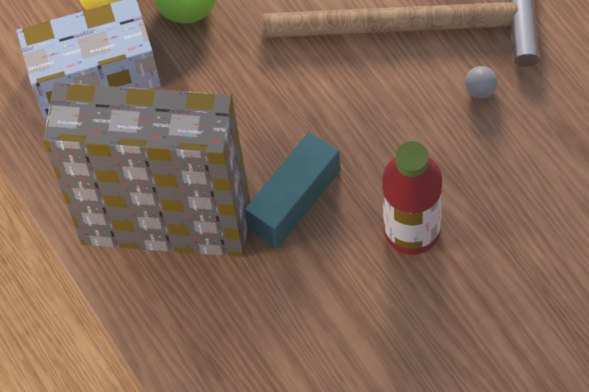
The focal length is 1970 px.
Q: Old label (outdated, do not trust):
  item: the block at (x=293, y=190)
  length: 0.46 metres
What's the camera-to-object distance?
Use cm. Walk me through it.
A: Physical size: about 11.2 cm
Edges: (256, 234), (328, 145)
Size in pixels = sqrt((328 - 256)^2 + (234 - 145)^2) = 114 px
Distance from the camera = focal length * physical size / size in pixels = 1970 * 11.2 / 114 = 193.5 cm
